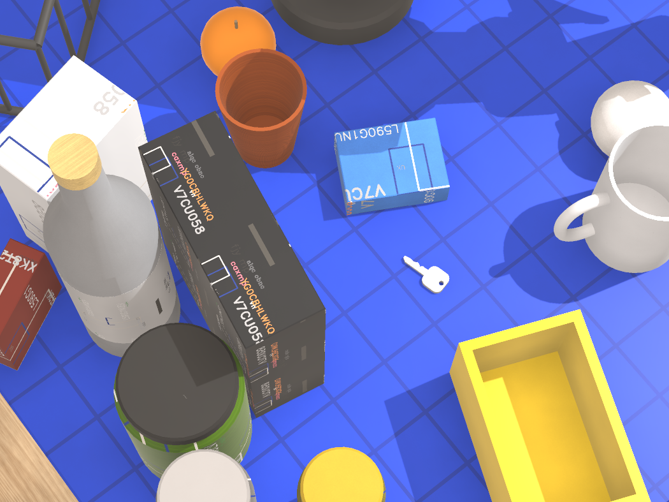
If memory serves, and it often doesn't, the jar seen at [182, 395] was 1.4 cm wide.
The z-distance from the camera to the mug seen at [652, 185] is 117.9 cm.
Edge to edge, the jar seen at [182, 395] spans 8.8 cm.
